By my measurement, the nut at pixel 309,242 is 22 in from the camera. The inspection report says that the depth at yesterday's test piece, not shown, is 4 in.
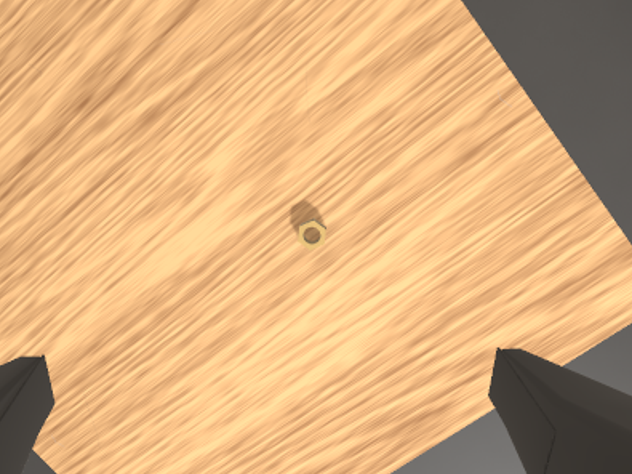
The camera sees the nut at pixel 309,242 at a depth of 22 in.
